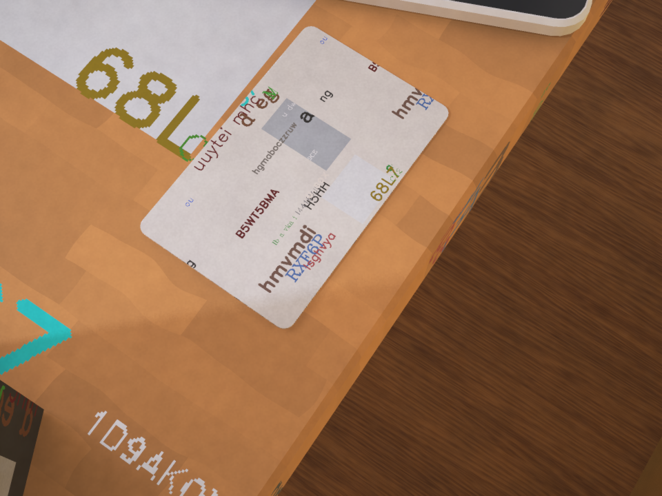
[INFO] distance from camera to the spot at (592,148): 1043 mm
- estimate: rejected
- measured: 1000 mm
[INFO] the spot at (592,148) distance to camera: 1000 mm
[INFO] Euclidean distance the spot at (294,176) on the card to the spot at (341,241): 24 mm
